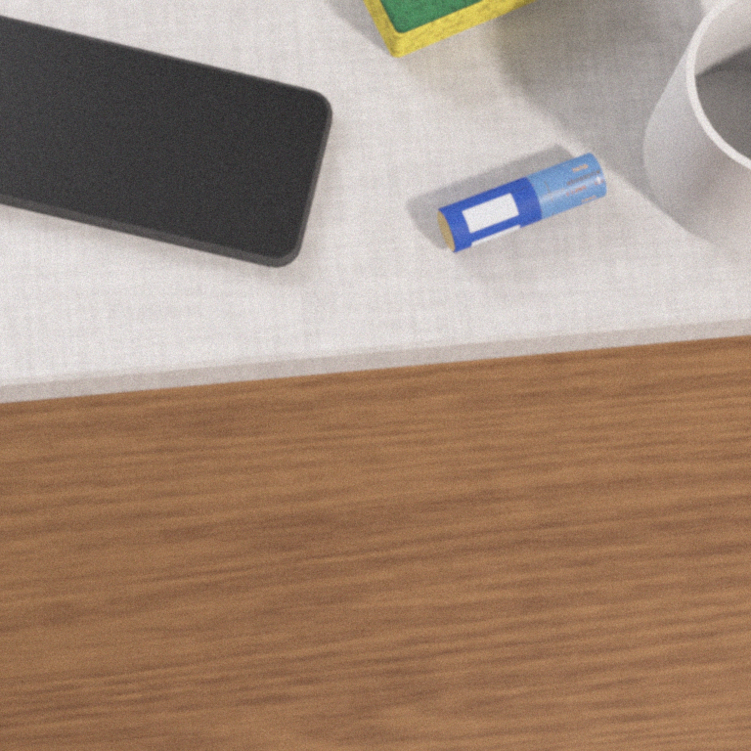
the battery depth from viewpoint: 77.2 cm.
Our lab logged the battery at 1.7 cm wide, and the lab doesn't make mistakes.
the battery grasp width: 1.7 cm.
